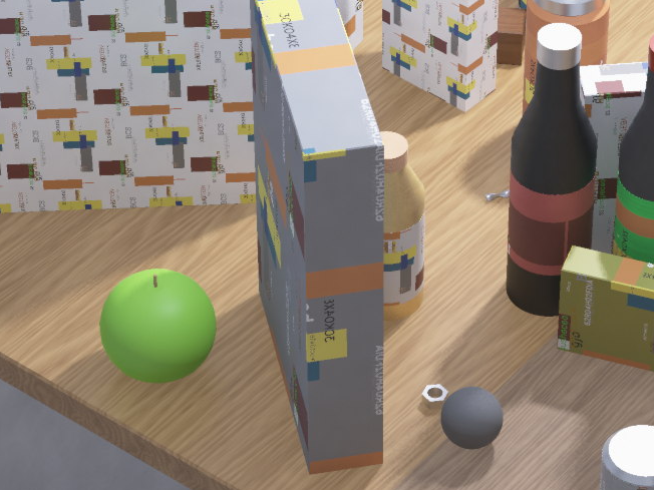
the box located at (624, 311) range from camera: 222 cm
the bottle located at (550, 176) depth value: 220 cm
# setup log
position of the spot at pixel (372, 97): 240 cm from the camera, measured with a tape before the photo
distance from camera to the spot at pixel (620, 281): 213 cm
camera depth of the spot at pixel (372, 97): 240 cm
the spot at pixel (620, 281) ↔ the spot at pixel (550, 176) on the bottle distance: 8 cm
